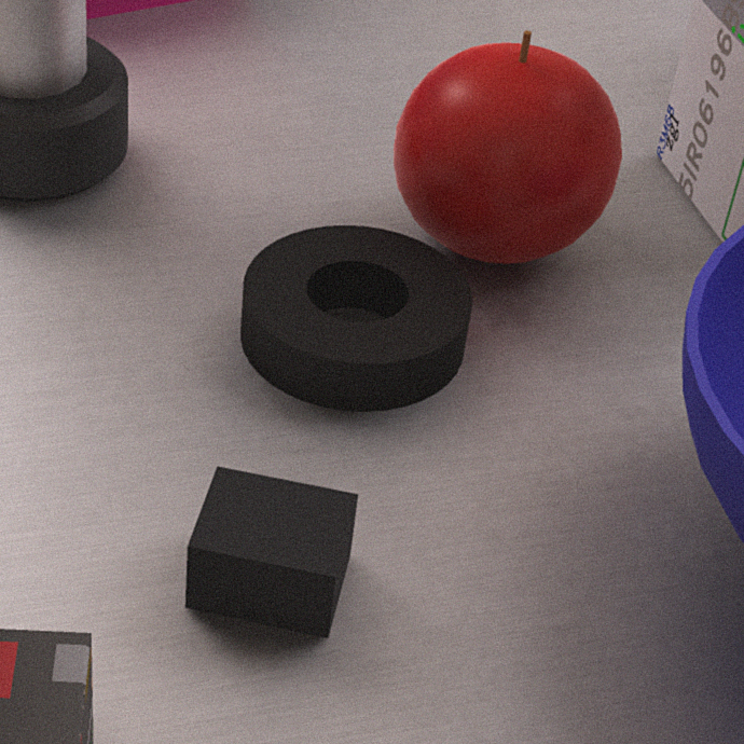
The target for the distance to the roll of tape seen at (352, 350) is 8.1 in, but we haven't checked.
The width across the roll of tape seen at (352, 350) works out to 2.7 in.
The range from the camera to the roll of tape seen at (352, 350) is 19.6 in.
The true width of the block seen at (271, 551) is 1.6 in.
